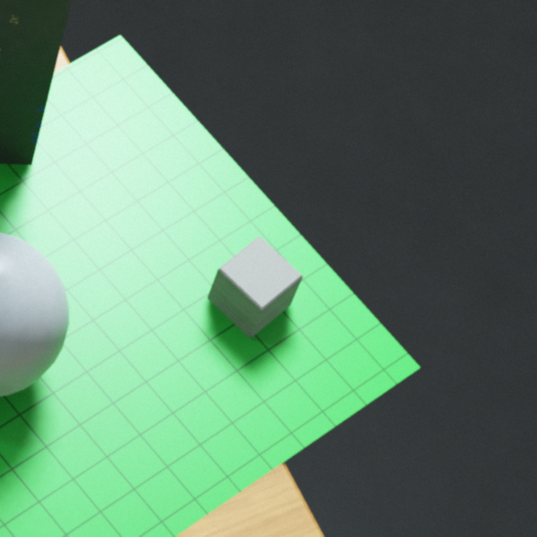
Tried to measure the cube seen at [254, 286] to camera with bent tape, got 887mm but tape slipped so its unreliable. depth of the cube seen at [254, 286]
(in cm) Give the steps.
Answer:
Real span ≈ 3.5 cm
Opposite edges: (226, 315), (282, 257)
Span in the image = √((282 − 226)² + (315 − 257)²) = 81 px
Focal length ≈ 2620 px
Distance = focal length × real span ÷ span in the image = 2620 × 3.5 ÷ 81 = 113.2 cm
